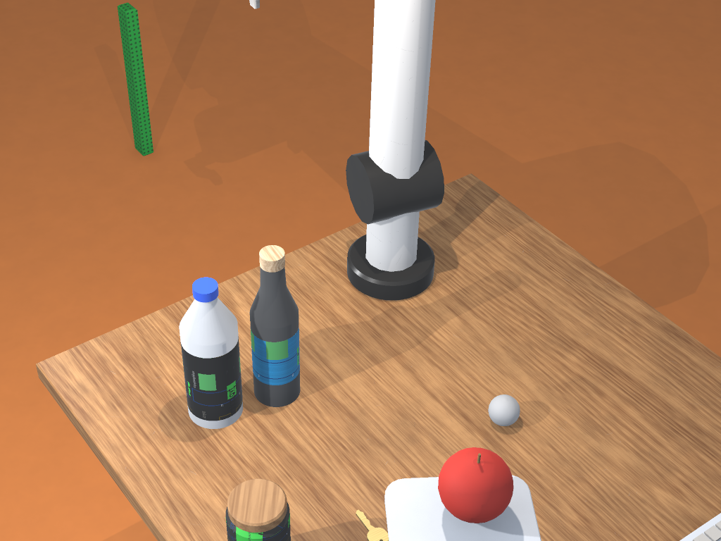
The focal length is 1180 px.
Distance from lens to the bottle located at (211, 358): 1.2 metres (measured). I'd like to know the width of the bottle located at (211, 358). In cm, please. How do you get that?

Depth = 120.0 cm (given)
Edge pixels: (182, 355), (238, 351)
Size in the image = √((238 − 182)² + (355 − 351)²) = 56 px
Physical size = depth × size in the image / focal length = 120.0 × 56 / 1180 = 5.7 cm
